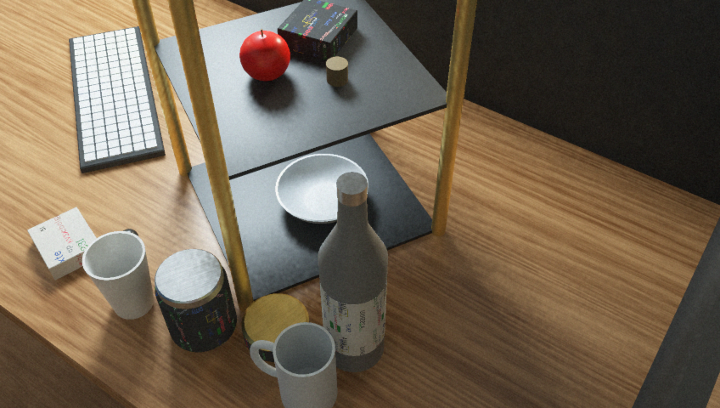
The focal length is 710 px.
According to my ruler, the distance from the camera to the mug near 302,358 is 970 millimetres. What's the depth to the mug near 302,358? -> Relative to the camera, the mug near 302,358 sits at a depth of 970 millimetres.
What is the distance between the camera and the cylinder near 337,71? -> The cylinder near 337,71 sits 960 millimetres from the camera.
